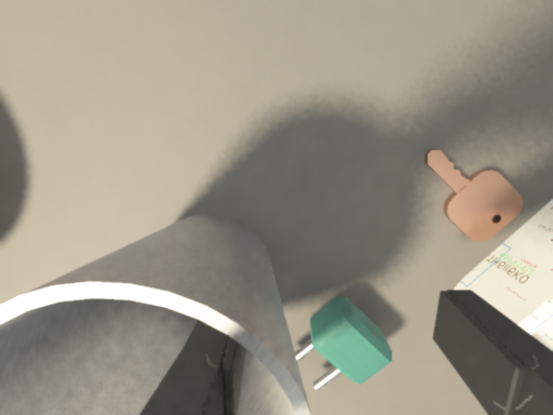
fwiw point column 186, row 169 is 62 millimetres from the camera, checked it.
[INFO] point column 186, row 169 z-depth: 62 millimetres
